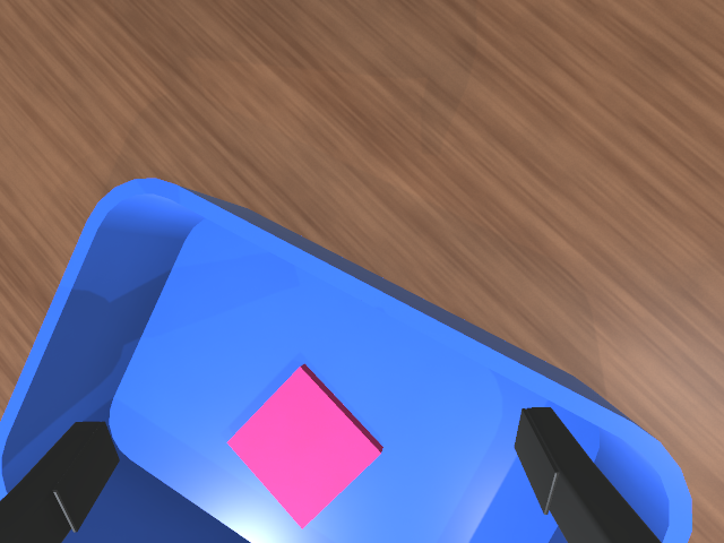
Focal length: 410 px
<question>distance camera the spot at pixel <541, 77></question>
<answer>21.7 centimeters</answer>
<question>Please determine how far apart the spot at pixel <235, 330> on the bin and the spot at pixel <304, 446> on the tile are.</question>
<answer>7.8 centimeters</answer>
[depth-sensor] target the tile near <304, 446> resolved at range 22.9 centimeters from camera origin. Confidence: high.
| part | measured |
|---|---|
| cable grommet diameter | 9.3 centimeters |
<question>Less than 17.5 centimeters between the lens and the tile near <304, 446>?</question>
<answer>Nope</answer>
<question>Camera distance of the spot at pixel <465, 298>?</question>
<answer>22.3 centimeters</answer>
